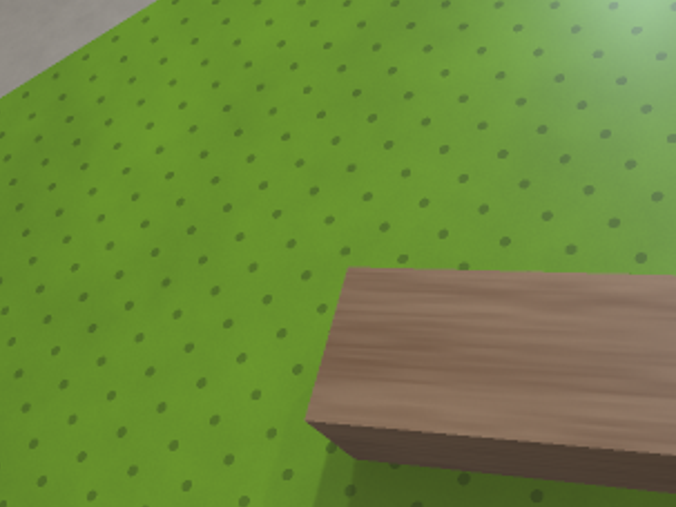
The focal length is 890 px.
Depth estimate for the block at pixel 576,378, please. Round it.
19 cm

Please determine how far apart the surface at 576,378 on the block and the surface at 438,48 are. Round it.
15 cm

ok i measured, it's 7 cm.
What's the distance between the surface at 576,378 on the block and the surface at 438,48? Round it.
7 cm

